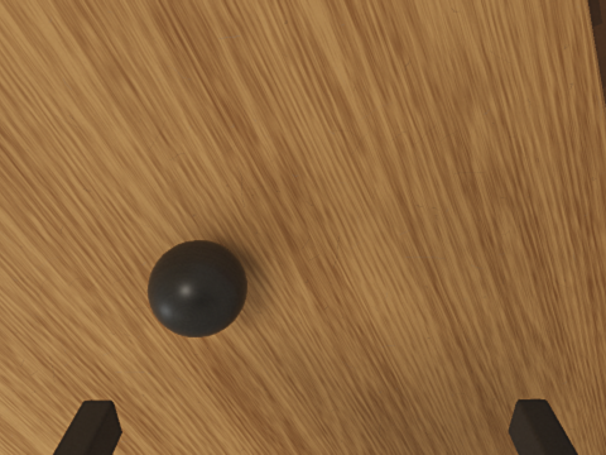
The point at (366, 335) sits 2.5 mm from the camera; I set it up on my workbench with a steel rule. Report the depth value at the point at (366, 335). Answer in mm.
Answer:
2.5 mm can't be right. It looks like about 223 mm.
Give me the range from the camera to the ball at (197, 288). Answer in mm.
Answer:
168 mm
